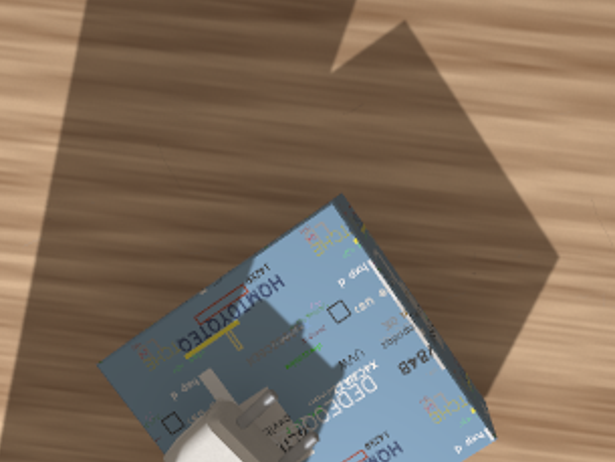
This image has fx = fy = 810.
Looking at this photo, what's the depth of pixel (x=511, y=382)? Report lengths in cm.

Around 30.3 centimeters

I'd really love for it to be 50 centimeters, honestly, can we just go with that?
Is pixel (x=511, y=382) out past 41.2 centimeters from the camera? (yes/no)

No

